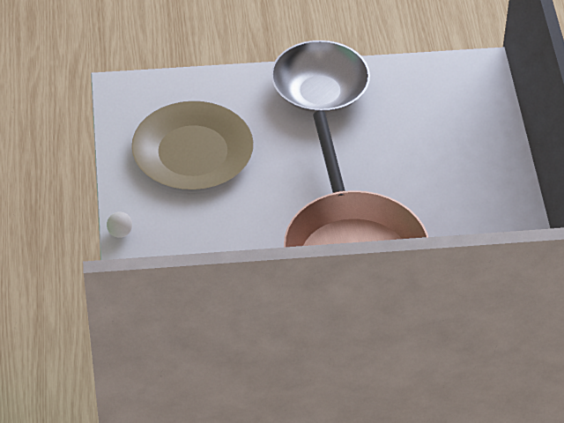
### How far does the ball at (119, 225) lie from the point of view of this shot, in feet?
10.6

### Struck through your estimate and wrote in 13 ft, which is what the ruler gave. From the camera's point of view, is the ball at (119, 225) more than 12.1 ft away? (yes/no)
yes

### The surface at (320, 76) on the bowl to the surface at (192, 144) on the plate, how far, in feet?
1.1

